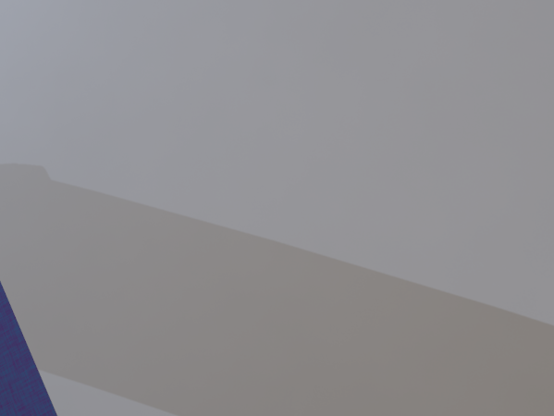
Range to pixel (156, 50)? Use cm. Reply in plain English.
Close to 27.2 centimetres.
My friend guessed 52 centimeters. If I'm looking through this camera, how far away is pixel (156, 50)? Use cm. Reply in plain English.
About 27.2 centimetres from the camera.
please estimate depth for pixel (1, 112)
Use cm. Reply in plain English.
That's 29.4 centimetres.
